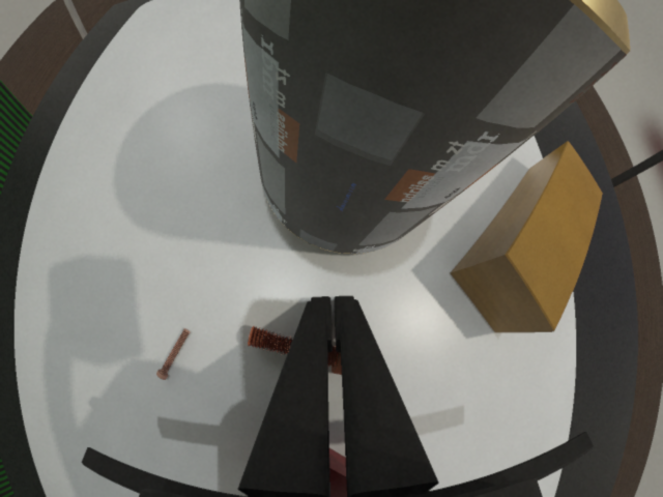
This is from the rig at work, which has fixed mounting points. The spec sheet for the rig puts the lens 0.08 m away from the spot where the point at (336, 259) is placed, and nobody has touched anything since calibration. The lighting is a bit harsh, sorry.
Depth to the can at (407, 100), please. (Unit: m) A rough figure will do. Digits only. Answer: 0.02
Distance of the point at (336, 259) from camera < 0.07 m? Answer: No.
